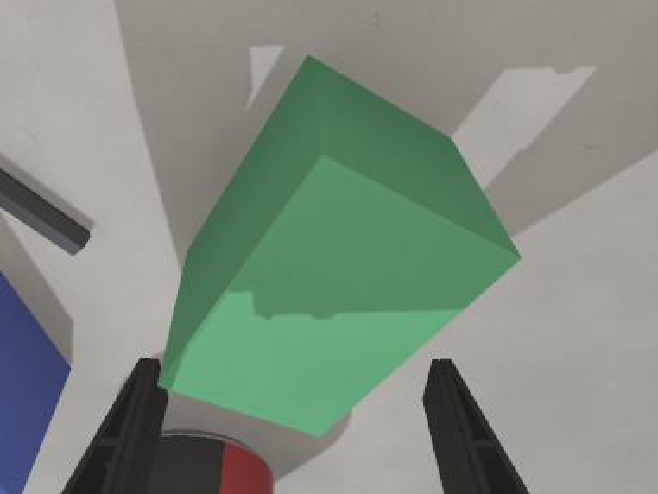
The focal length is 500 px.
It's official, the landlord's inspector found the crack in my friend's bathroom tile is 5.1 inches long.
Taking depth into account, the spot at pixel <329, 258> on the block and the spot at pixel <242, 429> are 5.6 inches apart.
